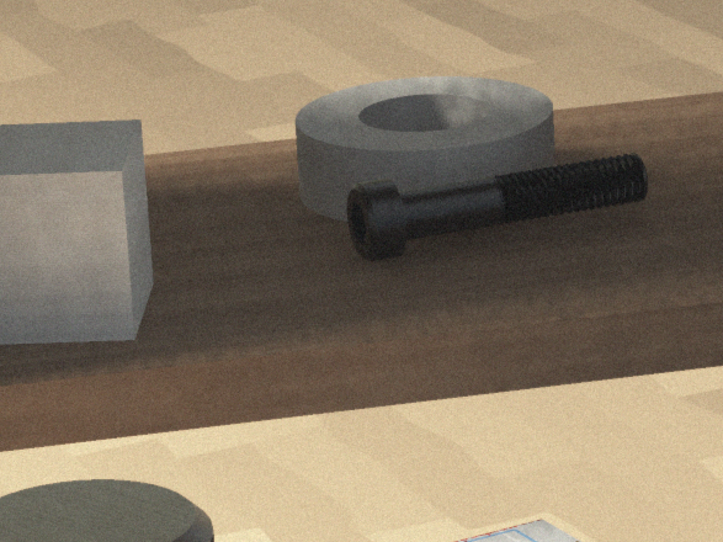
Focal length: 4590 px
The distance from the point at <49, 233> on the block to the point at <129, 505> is 0.142 m.
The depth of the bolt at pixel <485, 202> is 1.07 m.
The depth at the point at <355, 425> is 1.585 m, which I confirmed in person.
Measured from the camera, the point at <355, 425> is 1.585 m away.
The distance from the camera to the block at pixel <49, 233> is 1.019 m.
